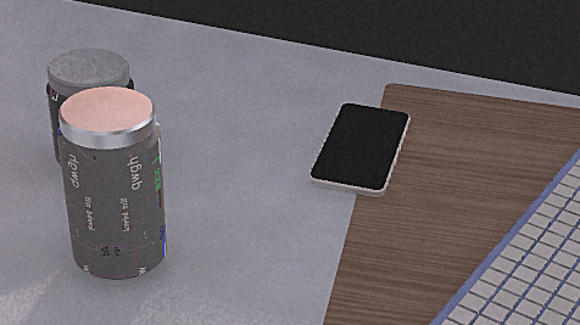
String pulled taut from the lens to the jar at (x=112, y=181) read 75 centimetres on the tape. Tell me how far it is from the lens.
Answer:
That's 75 centimetres.
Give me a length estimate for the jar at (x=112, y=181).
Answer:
16.4 centimetres.
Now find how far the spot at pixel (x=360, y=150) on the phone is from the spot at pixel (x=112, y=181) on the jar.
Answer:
32.6 centimetres
